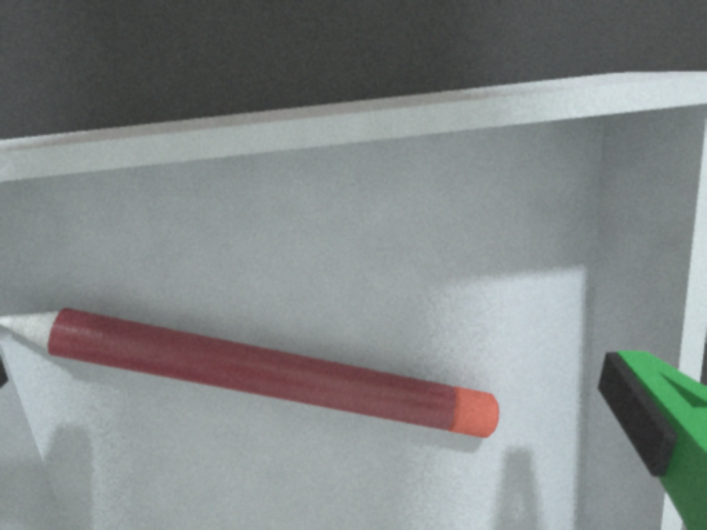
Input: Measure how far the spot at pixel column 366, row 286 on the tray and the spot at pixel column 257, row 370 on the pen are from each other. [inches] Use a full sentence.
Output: Measured point to point, the spot at pixel column 366, row 286 on the tray and the spot at pixel column 257, row 370 on the pen are 1.1 in apart.
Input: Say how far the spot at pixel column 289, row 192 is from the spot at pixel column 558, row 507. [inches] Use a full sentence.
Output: The direct distance between the spot at pixel column 289, row 192 and the spot at pixel column 558, row 507 works out to 4.1 in.
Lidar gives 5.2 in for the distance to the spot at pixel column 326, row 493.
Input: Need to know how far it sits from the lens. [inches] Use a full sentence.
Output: The spot at pixel column 326, row 493 sits 5.2 in from the camera.
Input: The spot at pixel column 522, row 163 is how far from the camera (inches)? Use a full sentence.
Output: The camera is separated from the spot at pixel column 522, row 163 by 4.3 in.
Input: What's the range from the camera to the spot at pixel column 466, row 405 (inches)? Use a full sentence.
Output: The distance from the camera to the spot at pixel column 466, row 405 is 4.6 in.
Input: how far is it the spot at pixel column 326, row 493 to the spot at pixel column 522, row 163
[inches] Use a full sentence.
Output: The direct distance between the spot at pixel column 326, row 493 and the spot at pixel column 522, row 163 works out to 3.5 in.
